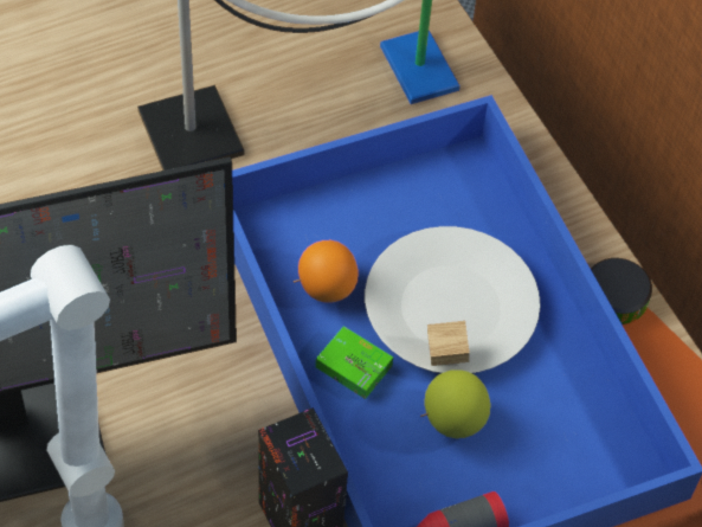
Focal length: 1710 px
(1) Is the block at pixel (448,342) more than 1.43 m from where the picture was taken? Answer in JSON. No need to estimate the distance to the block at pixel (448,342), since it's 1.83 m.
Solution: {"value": true}
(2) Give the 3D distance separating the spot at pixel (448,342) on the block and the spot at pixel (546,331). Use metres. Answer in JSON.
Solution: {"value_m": 0.14}
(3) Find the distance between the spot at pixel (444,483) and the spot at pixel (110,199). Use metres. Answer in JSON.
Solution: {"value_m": 0.51}
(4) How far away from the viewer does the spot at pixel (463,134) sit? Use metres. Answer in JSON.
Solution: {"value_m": 2.04}
